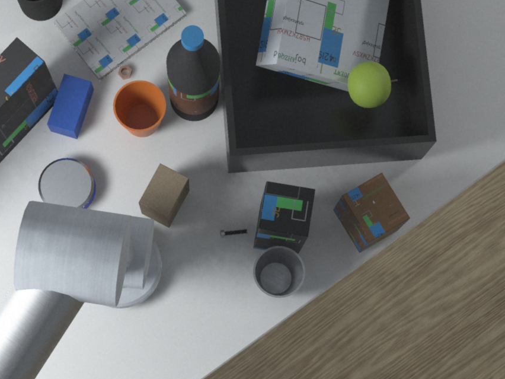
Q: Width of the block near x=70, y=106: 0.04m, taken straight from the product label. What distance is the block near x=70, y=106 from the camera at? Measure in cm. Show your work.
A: Actual span = 4.0 cm, as given
Endpoints: (54, 101), (86, 111)
Span in the image = √((86 - 54)² + (111 - 101)²) = 34 px
Focal length ≈ 1190 px
Distance = focal length × actual span / span in the image = 1190 × 4.0 / 34 = 140.0 cm
